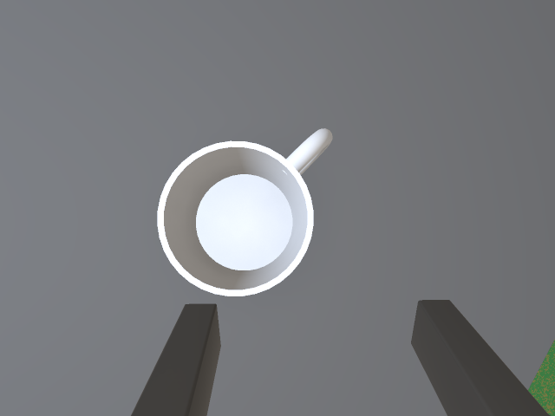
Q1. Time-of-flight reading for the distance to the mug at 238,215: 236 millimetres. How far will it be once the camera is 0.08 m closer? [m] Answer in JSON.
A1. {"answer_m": 0.156}

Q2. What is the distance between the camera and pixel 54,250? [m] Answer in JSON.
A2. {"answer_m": 0.232}

